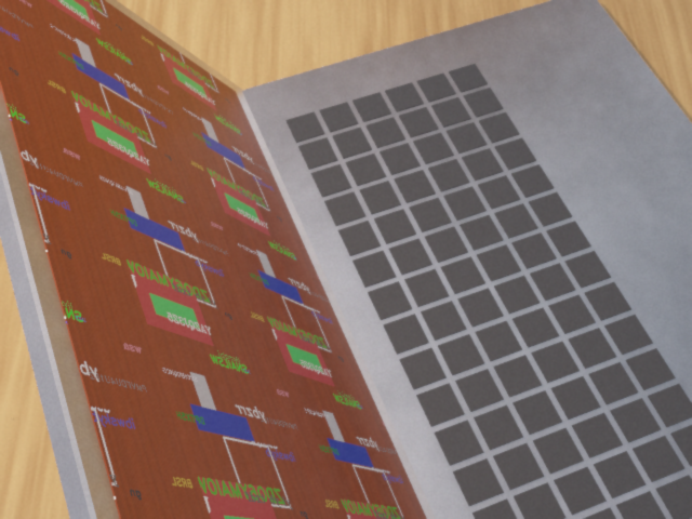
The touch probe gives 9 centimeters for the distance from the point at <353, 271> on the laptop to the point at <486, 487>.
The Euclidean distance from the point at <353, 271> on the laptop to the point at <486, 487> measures 9 centimeters.
